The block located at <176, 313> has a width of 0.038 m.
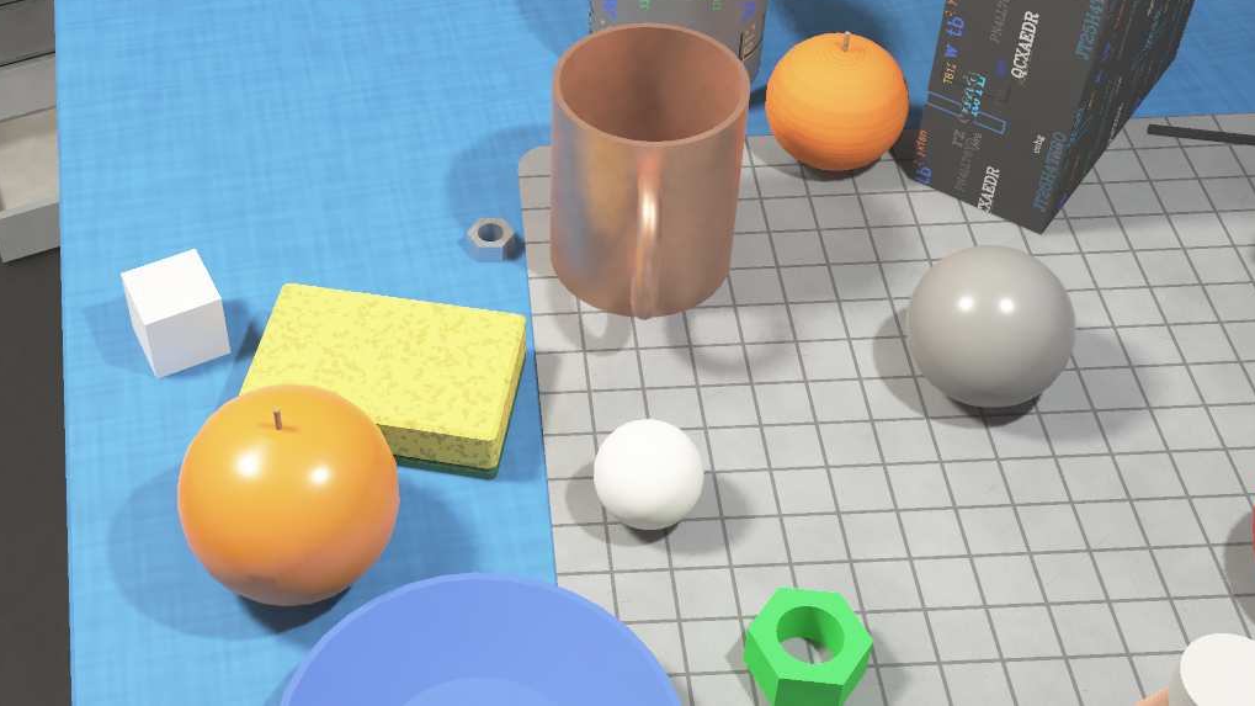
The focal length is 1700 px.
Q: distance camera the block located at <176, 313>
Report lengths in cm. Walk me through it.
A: True span = 3.8 cm, as given
Edges: (133, 328), (219, 297)
Span in pixels = √((219 - 133)² + (328 - 297)²) = 91 px
Distance = focal length · true span / span in pixels = 1700 · 3.8 / 91 = 71.0 cm
